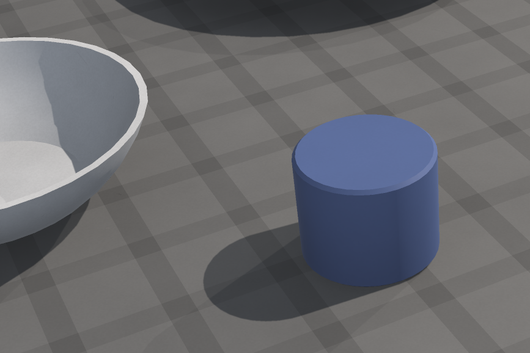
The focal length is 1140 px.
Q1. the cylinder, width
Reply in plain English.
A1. Measured across, the cylinder comes to 47 millimeters.

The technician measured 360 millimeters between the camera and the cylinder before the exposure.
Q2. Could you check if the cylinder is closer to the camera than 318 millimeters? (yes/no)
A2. No.

